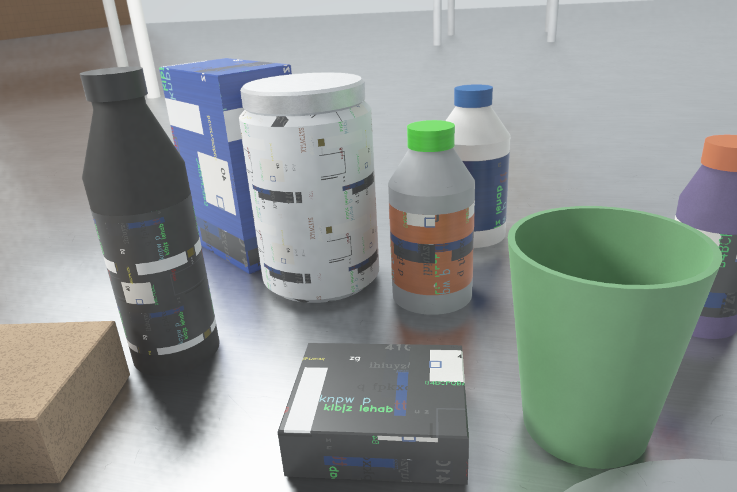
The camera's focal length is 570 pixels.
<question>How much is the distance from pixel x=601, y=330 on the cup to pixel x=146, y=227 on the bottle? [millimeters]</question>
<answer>I'd say 226 millimeters.</answer>
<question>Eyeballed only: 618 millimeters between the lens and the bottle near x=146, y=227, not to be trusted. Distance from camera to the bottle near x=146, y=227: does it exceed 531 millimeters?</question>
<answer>Nope.</answer>
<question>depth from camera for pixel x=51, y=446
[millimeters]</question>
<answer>260 millimeters from the camera.</answer>
